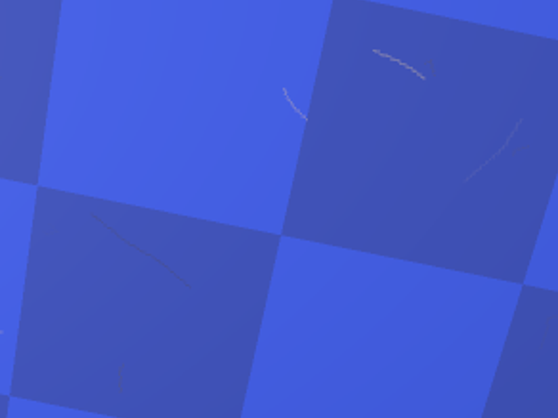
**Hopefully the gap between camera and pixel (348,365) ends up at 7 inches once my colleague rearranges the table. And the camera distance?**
9.7 inches.

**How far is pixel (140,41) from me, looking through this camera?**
8.6 inches.

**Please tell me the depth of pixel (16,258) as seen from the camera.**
9.4 inches.

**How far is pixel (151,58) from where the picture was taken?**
8.6 inches.

